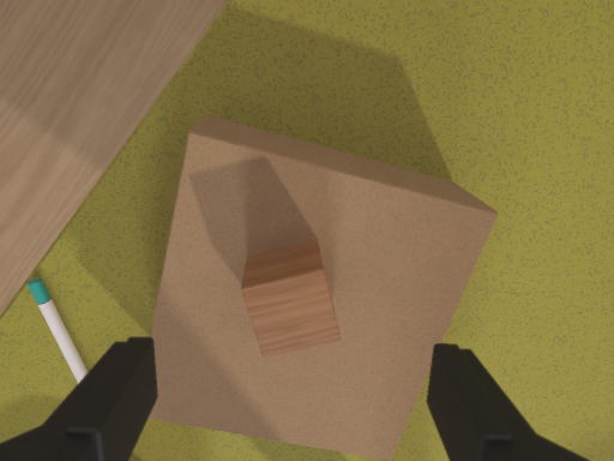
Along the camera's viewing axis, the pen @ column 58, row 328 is 272 mm out.
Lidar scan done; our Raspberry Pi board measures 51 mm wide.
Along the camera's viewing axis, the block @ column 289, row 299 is 178 mm out.
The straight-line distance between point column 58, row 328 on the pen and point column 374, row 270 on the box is 193 mm.
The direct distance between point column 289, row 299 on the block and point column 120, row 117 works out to 971 mm.
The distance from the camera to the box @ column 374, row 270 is 212 mm.
